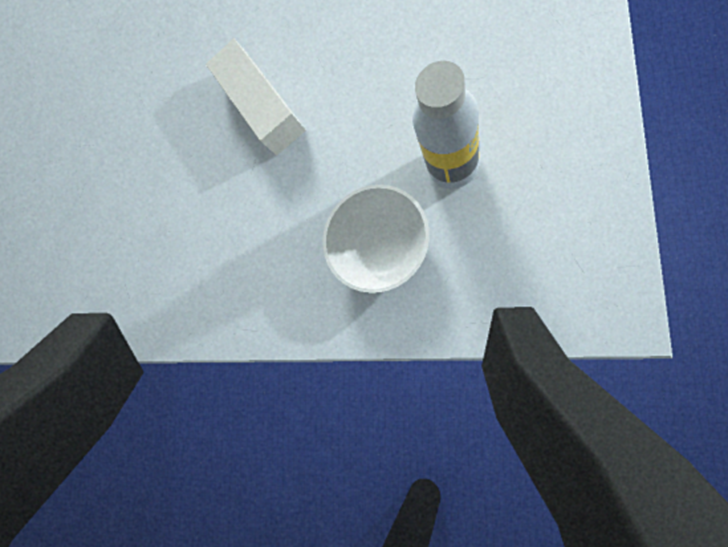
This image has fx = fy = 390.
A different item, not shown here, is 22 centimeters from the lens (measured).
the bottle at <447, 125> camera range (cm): 24.9
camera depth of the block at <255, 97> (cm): 37.6
